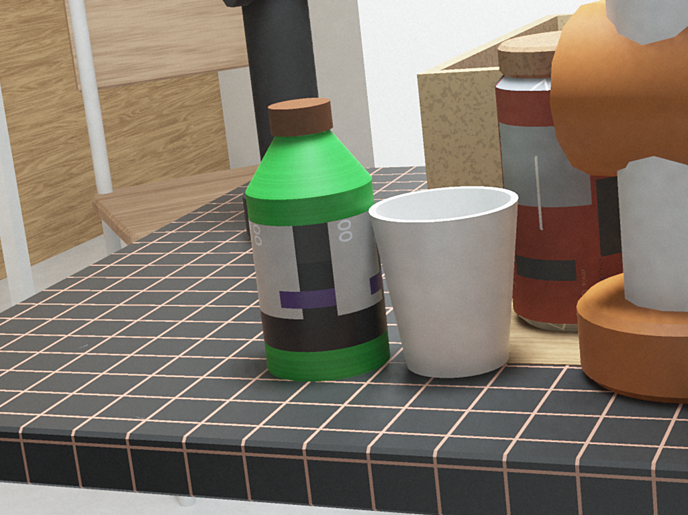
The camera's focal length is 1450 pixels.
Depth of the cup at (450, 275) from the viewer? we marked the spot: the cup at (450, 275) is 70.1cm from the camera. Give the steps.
Depth = 70.1 cm (your figure)
No estimate is needed, so the answer is 70.1 cm.
